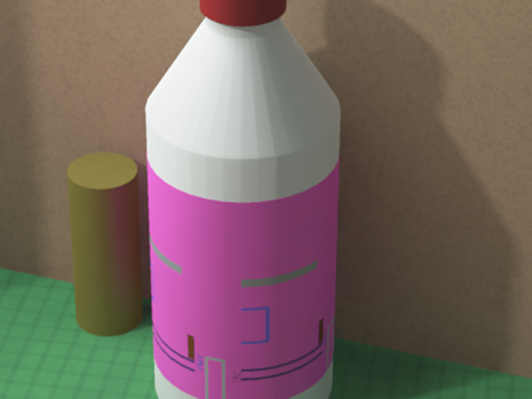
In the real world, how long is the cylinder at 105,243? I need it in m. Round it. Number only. 0.08
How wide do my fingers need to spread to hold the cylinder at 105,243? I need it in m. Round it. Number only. 0.03
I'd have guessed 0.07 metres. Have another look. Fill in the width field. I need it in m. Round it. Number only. 0.03
